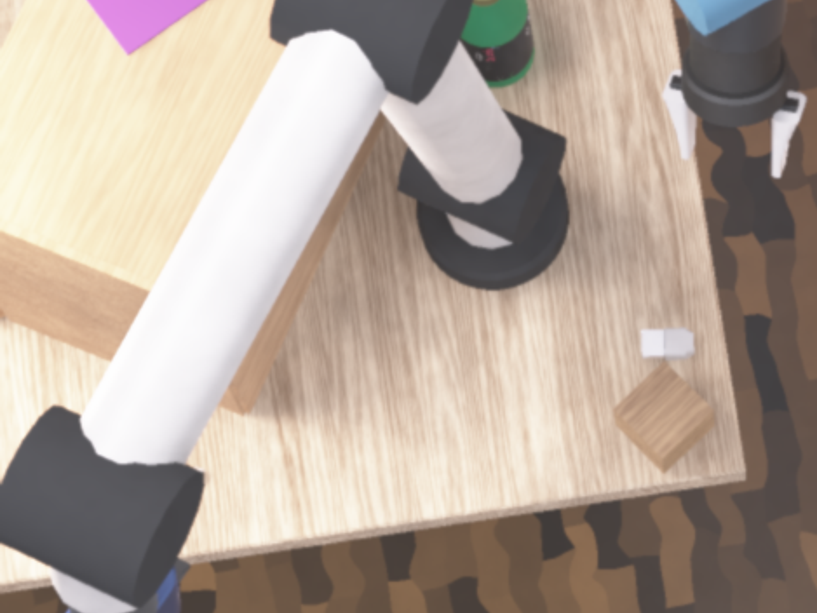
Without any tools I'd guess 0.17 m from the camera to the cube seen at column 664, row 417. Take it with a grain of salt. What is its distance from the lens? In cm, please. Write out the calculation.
True span ≈ 5.6 cm
Endpoints: (635, 445), (692, 388)
Span in the image = √((692 - 635)² + (445 - 388)²) = 81 px
Focal length ≈ 3880 px
Distance = focal length × true span / span in the image = 3880 × 5.6 / 81 = 268.2 cm
